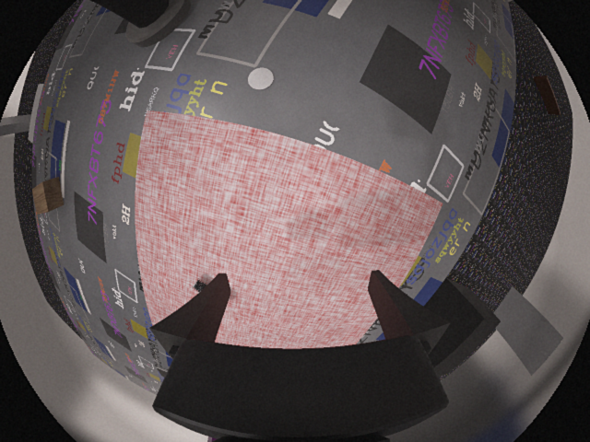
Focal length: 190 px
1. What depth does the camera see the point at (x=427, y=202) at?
about 19.2 cm
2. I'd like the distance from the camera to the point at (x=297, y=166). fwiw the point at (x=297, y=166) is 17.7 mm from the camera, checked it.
That 17.7 mm doesn't fit this picture. I'd estimate 17.7 cm.
